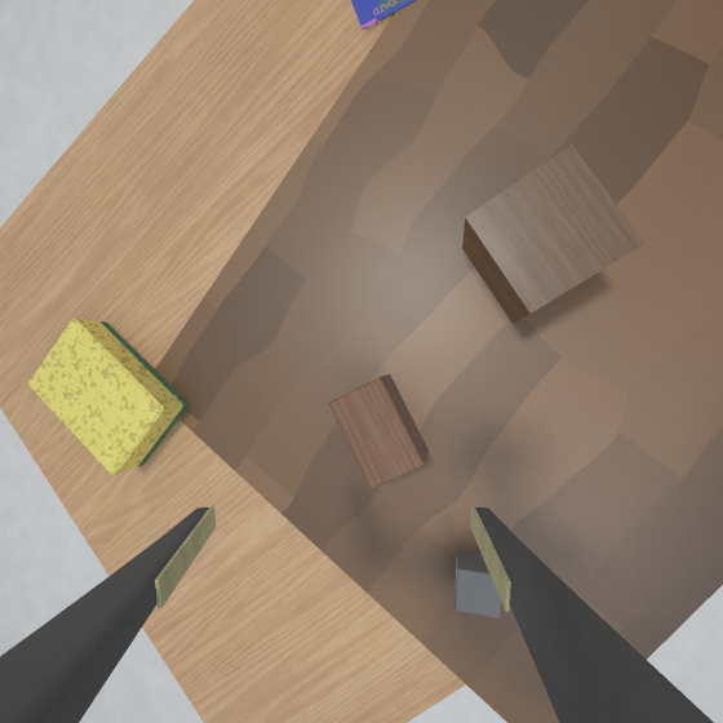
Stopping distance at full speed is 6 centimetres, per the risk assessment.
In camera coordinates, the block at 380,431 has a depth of 23 centimetres.
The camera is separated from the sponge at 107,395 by 28 centimetres.
